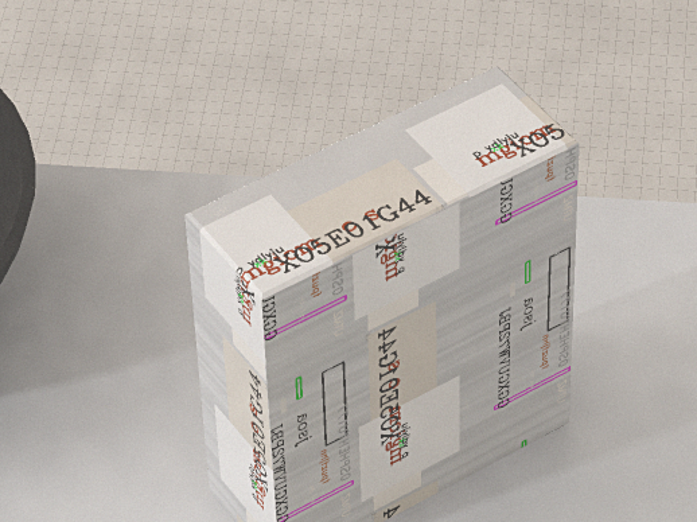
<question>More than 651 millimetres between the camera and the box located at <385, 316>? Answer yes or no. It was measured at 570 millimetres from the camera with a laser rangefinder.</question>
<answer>no</answer>
